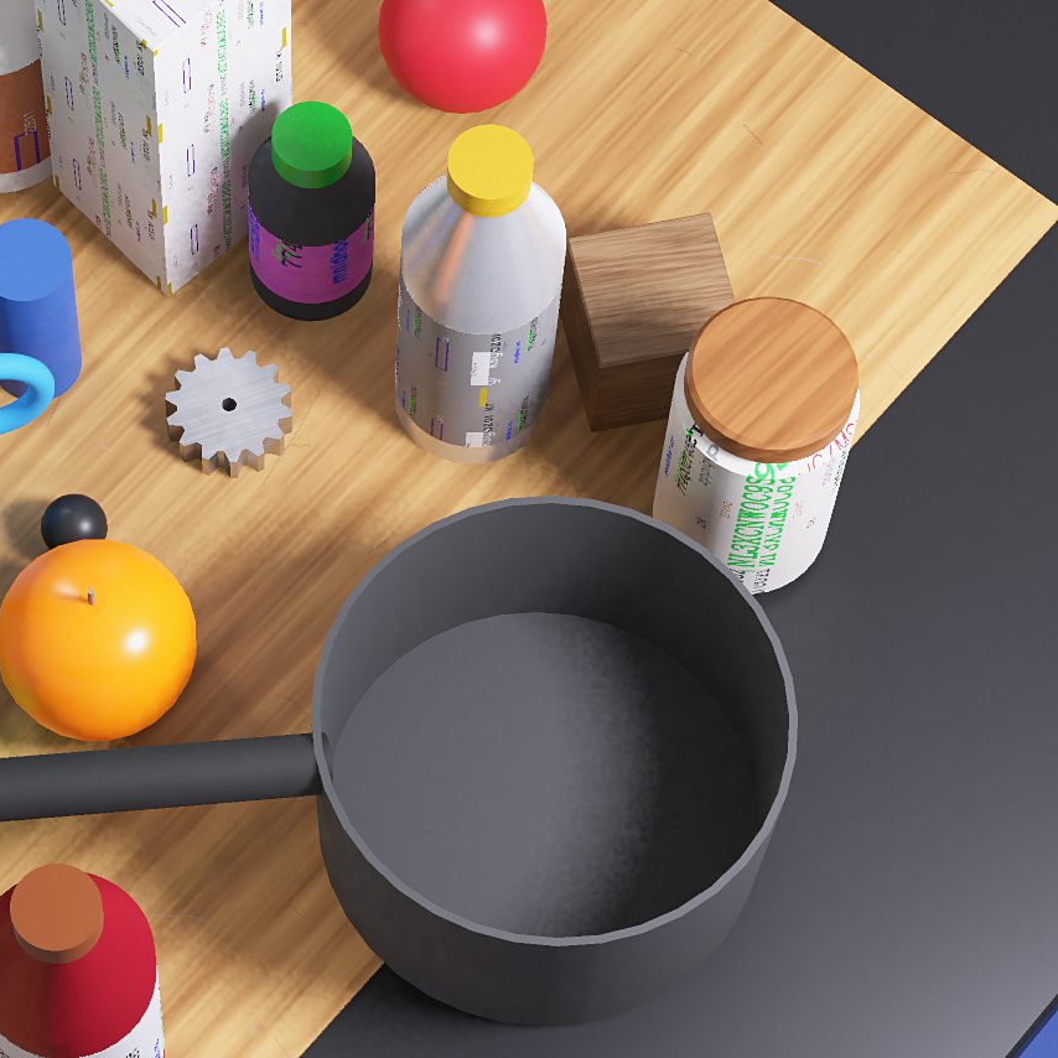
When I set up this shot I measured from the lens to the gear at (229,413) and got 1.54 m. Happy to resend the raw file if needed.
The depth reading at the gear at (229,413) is 1.54 m.
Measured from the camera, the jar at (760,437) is 1.41 m away.
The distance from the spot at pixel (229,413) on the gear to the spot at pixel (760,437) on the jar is 0.22 m.
